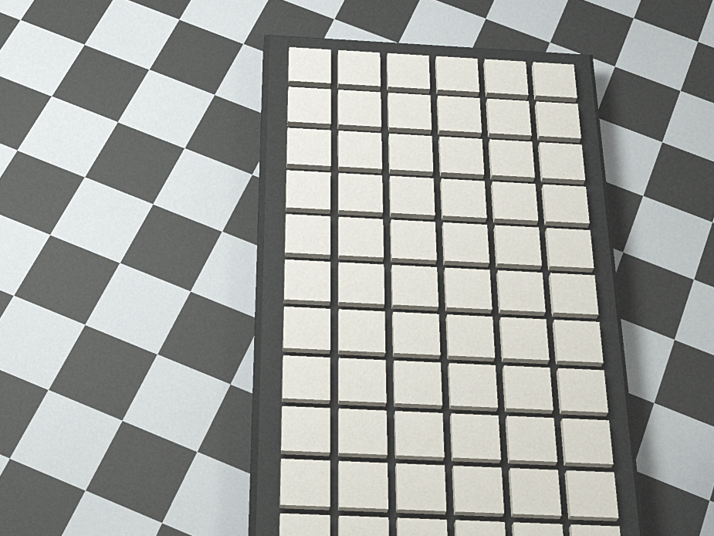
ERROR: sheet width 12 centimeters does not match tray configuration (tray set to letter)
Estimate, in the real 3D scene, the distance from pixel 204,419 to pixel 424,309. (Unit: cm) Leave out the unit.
8.6
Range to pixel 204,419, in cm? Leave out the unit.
54
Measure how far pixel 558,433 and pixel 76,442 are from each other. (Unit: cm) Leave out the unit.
16.3
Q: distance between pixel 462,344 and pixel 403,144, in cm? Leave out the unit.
8.5
